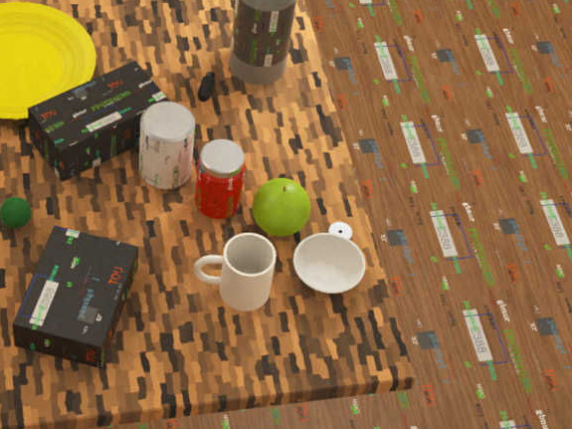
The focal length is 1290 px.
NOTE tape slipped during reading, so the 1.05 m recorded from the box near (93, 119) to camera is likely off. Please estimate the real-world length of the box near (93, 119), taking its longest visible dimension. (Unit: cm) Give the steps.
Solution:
Depth: about 182.3 cm
Edges: (36, 148), (160, 89)
Apparent size = sqrt((160 - 36)^2 + (148 - 89)^2) = 137 px
True size = depth * apparent size / focal length = 182.3 * 137 / 1290 = 19.4 cm
